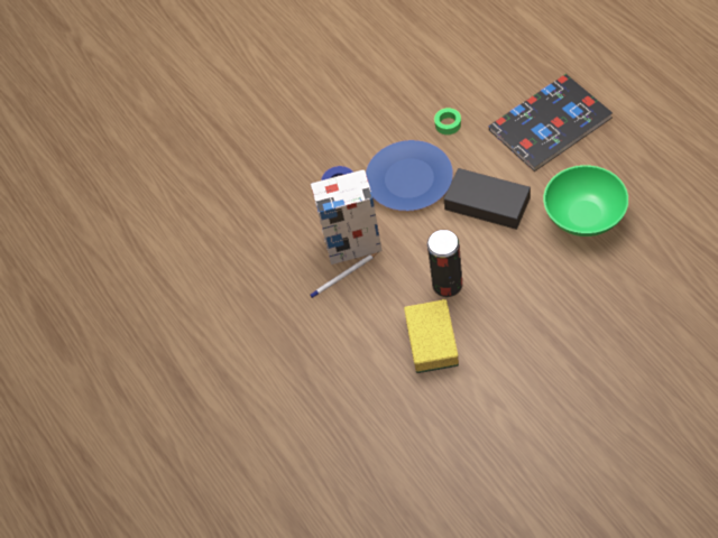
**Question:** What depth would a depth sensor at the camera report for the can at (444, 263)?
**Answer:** roughly 2.06 m

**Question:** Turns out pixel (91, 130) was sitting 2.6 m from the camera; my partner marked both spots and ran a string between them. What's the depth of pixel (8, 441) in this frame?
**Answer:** roughly 2.23 m

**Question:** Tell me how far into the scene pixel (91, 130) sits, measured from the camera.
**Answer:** 2.6 m

